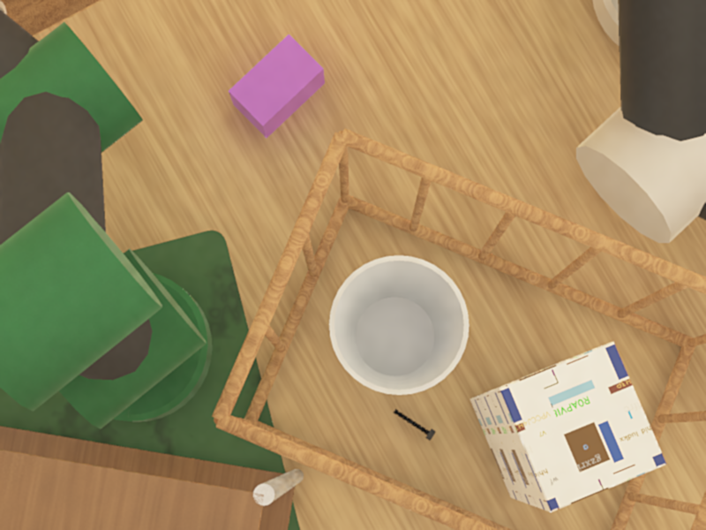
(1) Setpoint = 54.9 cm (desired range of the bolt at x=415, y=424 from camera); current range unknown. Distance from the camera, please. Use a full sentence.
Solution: The bolt at x=415, y=424 has a depth from the camera of 87.8 cm.
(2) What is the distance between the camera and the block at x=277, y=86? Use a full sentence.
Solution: The depth of the block at x=277, y=86 is 88 cm.
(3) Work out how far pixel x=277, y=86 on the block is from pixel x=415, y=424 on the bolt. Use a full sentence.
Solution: Measured in 3D, the distance from pixel x=277, y=86 on the block to pixel x=415, y=424 on the bolt is 24.7 cm.
